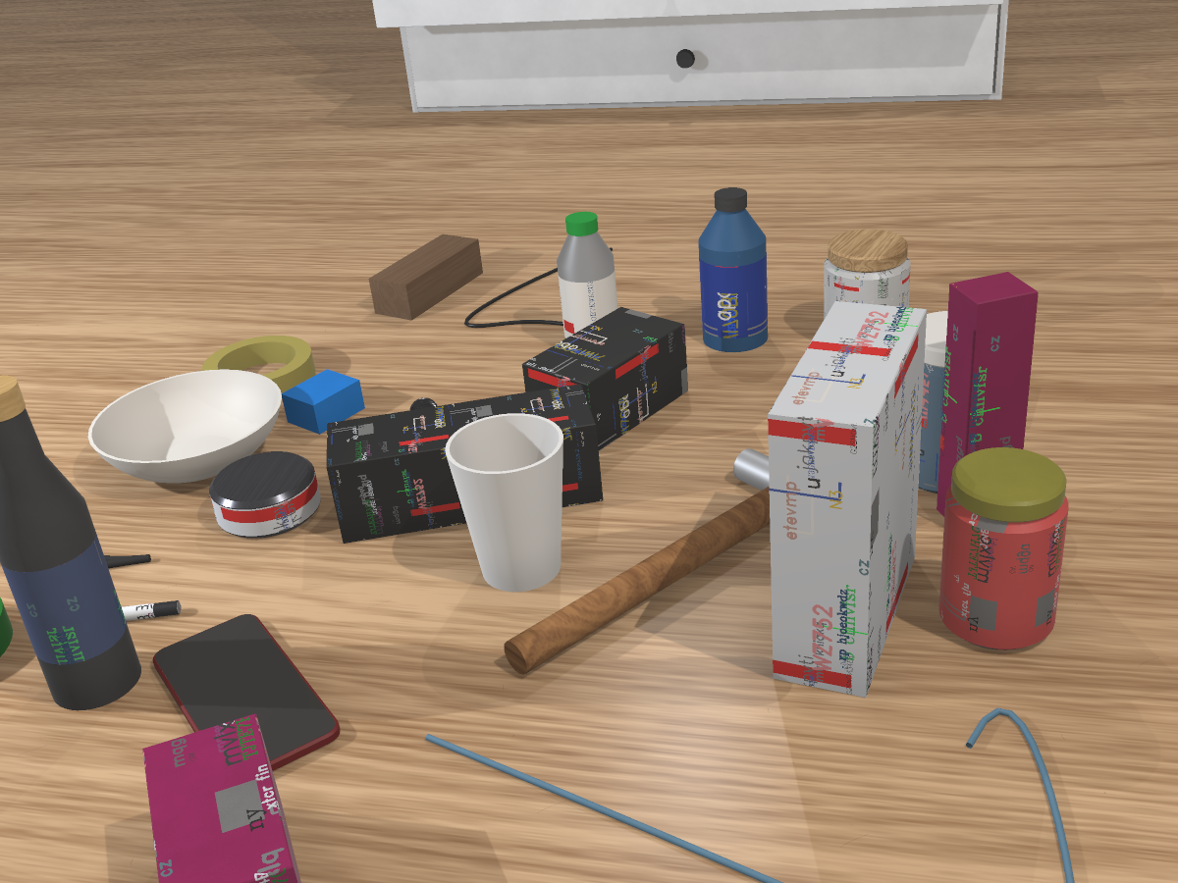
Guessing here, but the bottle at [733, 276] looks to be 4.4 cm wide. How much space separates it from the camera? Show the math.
Physical size ≈ 6.1 cm
Edge pixels: (700, 271), (766, 268)
Size in the image = √((766 - 700)² + (271 - 268)²) = 66 px
Focal length ≈ 1300 px
Distance = focal length × physical size / size in the image = 1300 × 6.1 / 66 = 120.2 cm
